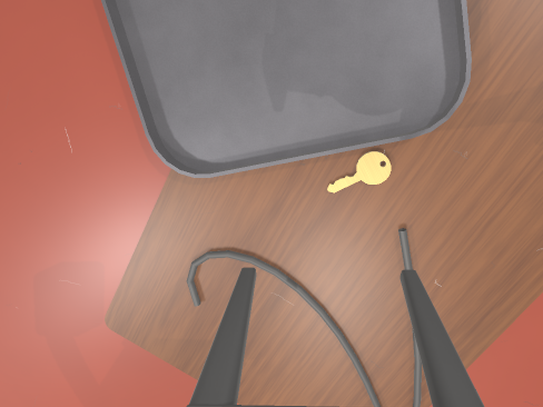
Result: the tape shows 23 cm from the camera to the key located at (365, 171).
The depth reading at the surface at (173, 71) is 24.1 cm.
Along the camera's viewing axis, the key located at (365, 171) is 23 cm out.
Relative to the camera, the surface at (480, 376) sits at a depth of 26.8 cm.
